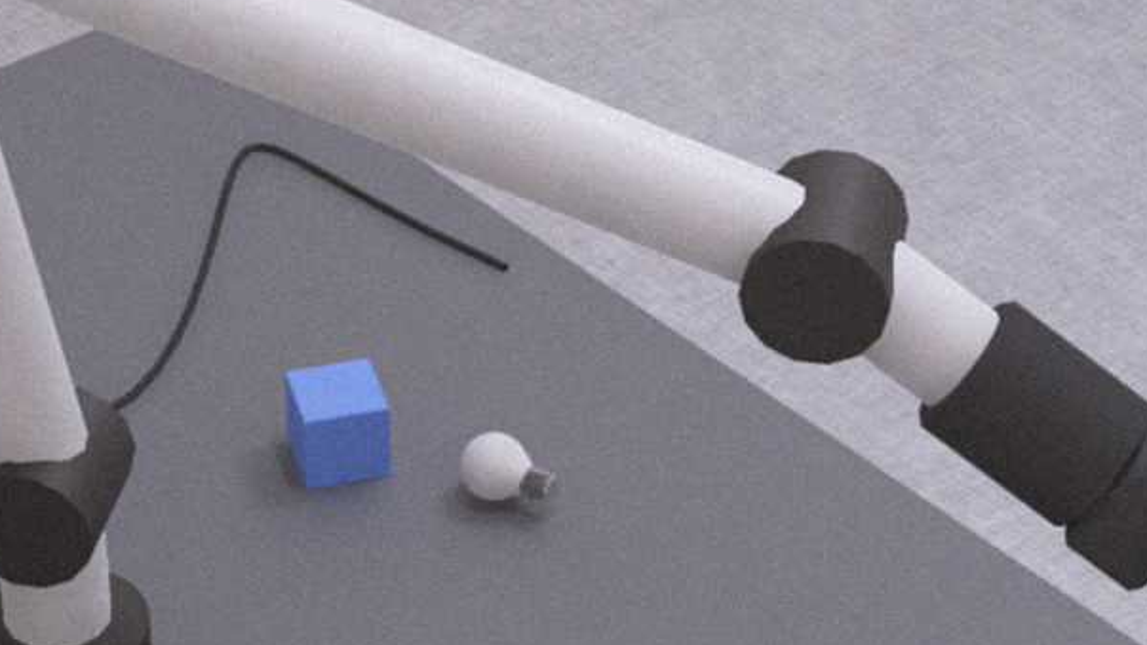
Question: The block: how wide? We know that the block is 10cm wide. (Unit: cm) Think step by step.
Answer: True size ≈ 10.0 cm (from the question)
No estimate is needed, so the answer is 10.0 cm.
